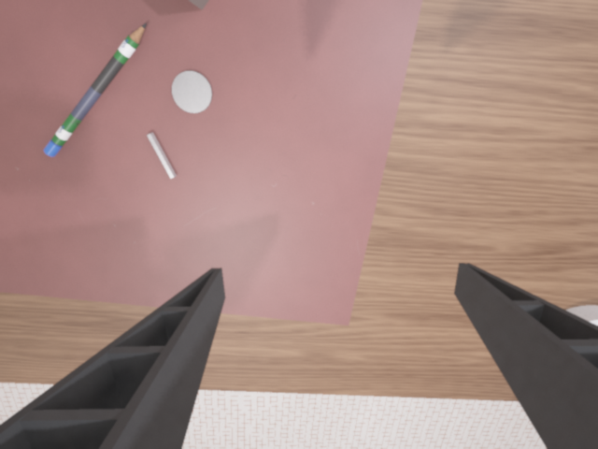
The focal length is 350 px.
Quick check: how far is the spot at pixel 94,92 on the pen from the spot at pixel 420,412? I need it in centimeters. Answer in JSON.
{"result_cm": 144.1}
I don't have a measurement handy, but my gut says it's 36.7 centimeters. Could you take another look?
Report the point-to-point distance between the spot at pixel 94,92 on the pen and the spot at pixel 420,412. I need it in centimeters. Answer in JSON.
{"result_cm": 144.1}
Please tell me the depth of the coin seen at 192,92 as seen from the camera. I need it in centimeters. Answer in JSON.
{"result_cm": 21.3}
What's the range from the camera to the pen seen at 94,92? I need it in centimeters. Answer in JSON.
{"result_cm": 20.8}
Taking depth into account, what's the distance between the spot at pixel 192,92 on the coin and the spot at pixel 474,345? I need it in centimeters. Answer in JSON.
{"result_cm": 29.7}
